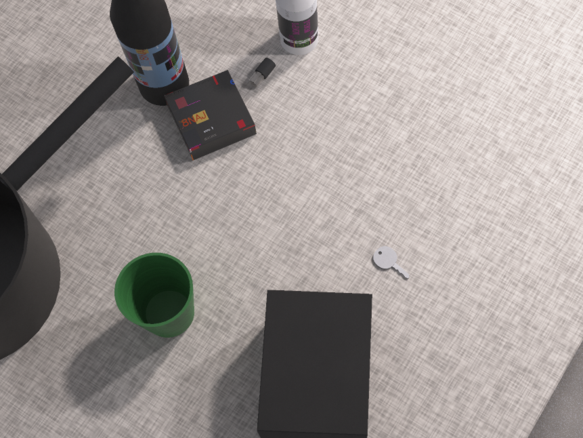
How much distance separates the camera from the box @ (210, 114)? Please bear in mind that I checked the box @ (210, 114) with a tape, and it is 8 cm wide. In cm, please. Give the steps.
Real size = 8.0 cm, as given
Edges: (178, 128), (242, 101)
Apparent size = √((242 − 178)² + (128 − 101)²) = 69 px
Focal length ≈ 890 px
Depth = focal length × real size / apparent size = 890 × 8.0 / 69 = 103.2 cm
